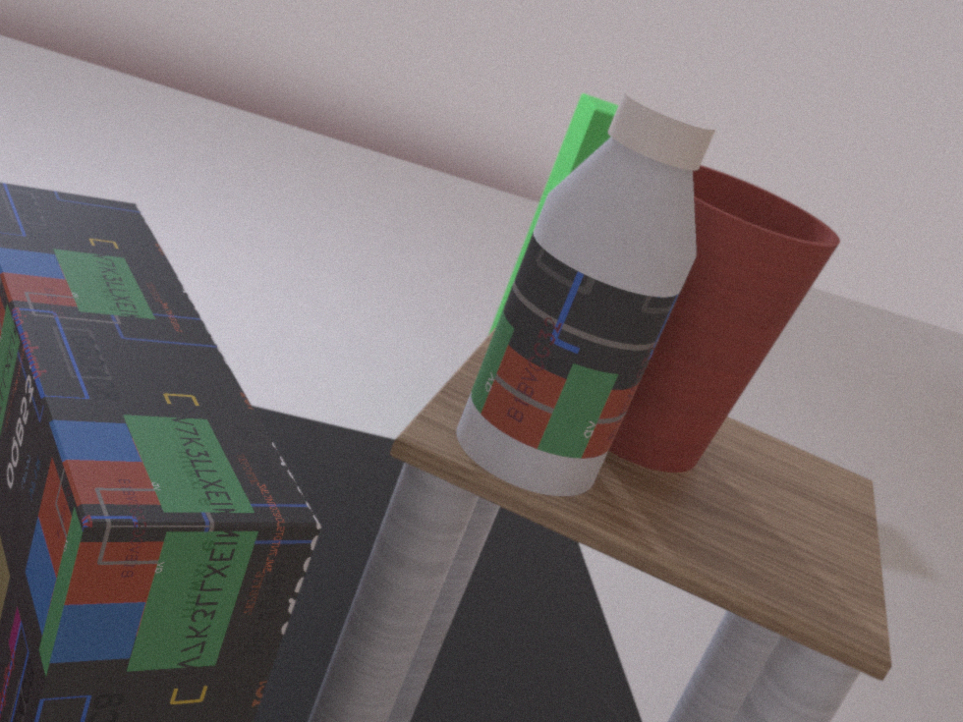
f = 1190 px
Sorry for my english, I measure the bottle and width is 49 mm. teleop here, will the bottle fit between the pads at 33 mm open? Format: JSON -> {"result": false}
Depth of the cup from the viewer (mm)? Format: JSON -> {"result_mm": 399}
